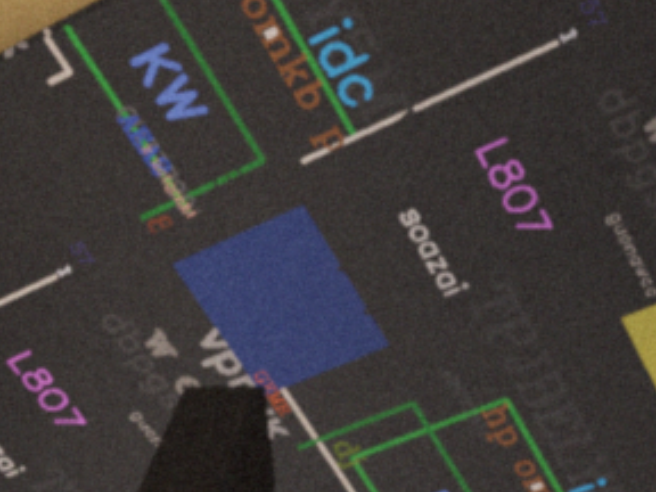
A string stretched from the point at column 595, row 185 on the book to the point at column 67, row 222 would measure 3 in.
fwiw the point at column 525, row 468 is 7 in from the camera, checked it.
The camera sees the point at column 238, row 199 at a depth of 6 in.
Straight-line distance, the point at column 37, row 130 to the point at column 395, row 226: 2 in.
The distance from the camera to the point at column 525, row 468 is 7 in.
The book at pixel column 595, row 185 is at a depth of 6 in.
